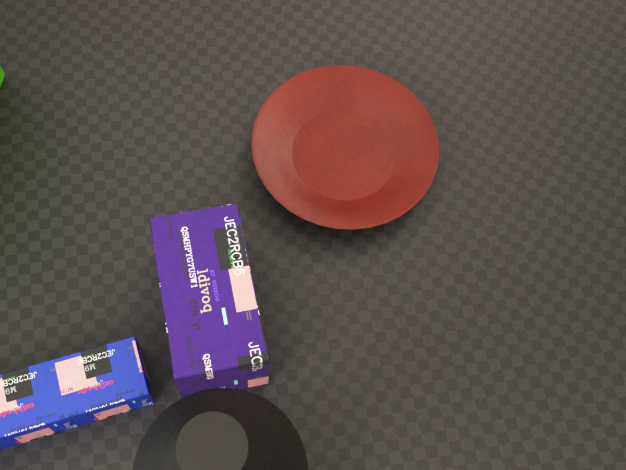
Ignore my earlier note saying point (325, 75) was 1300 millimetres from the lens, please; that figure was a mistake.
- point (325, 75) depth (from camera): 773 millimetres
